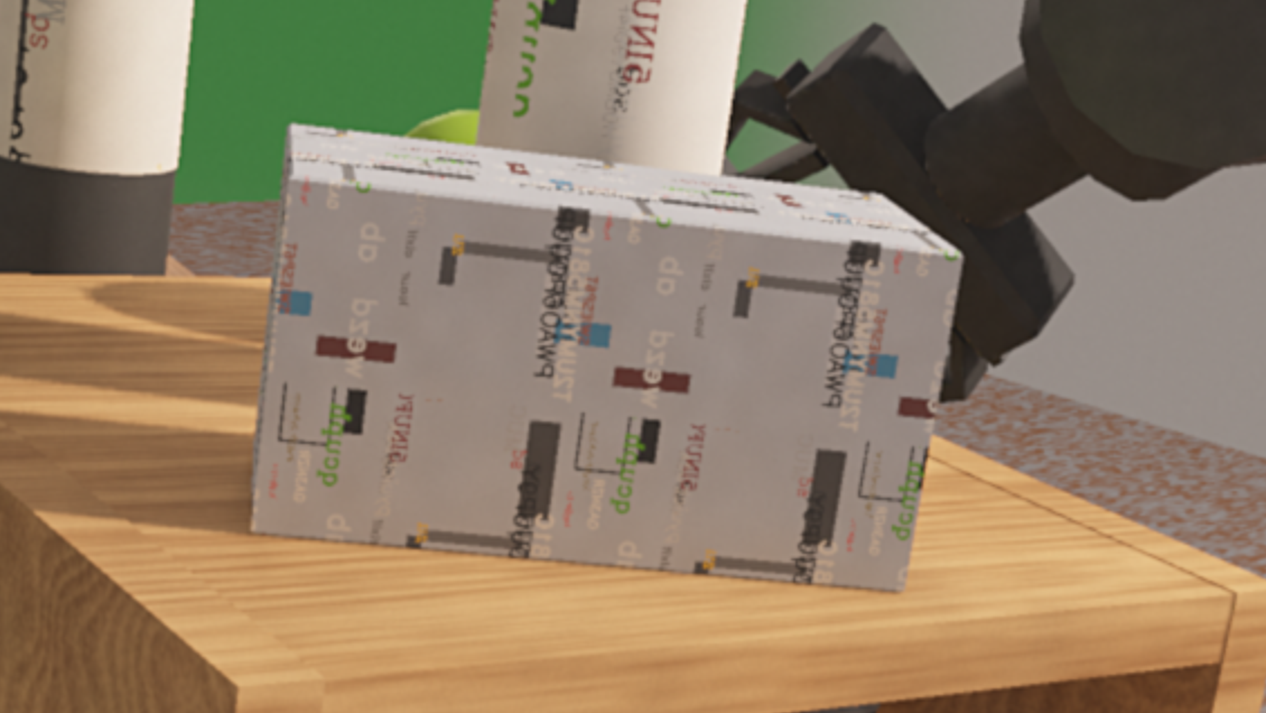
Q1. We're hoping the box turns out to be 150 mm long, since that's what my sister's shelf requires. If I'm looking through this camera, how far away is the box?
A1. Maybe 484 mm.

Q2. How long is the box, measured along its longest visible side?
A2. 135 mm or so.

